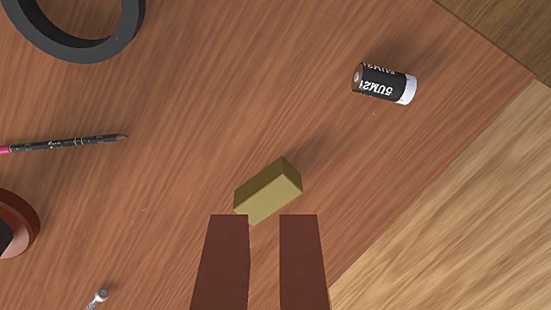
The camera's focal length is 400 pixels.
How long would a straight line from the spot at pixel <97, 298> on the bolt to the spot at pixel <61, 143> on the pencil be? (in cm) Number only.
21.8
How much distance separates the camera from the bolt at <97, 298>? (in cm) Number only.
49
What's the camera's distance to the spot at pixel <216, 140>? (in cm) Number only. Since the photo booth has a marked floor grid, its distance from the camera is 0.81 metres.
81
